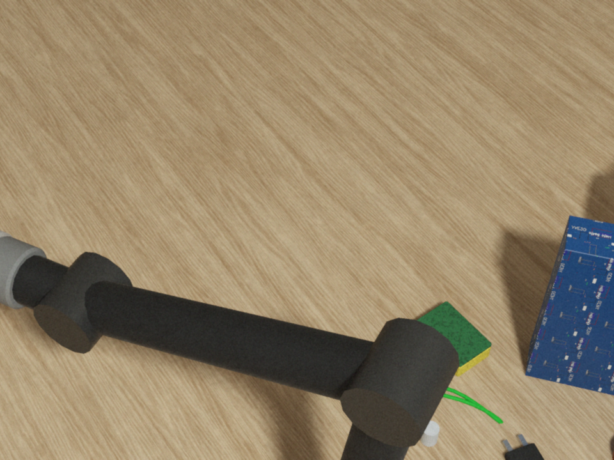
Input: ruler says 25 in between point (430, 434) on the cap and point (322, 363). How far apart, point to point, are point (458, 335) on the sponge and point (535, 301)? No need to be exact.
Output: Approximately 7 in
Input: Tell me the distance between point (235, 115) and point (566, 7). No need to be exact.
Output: Approximately 32 in
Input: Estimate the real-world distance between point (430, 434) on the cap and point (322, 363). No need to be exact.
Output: 25 in
